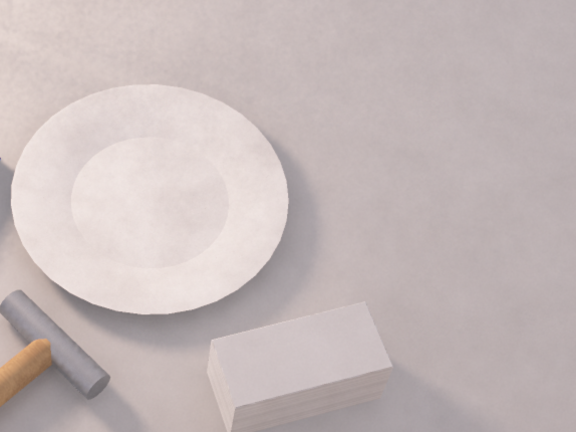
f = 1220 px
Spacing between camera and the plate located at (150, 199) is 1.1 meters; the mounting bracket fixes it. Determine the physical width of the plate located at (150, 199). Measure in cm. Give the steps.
Depth = 110.0 cm (as stated)
Opposite edges: (11, 199), (287, 199)
Apparent size = 287 − 11 = 276 px
True size = depth × apparent size / focal length = 110.0 × 276 / 1220 = 24.9 cm
